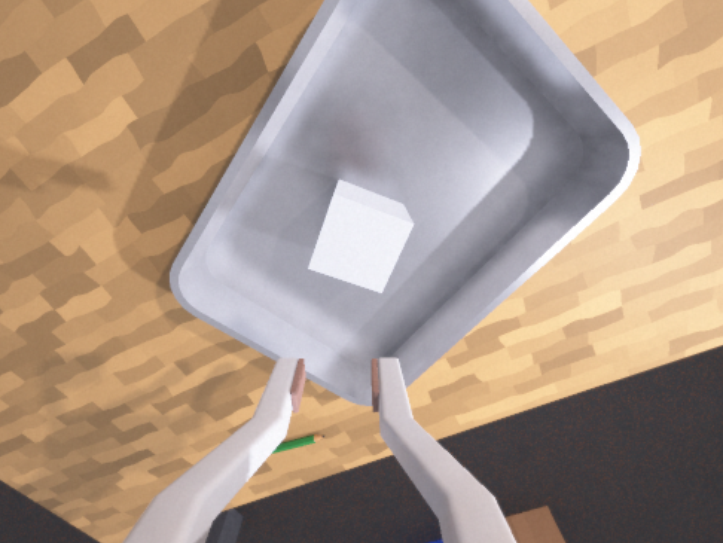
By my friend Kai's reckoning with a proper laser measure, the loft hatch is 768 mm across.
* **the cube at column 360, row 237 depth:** 208 mm
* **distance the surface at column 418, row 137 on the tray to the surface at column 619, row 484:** 2564 mm
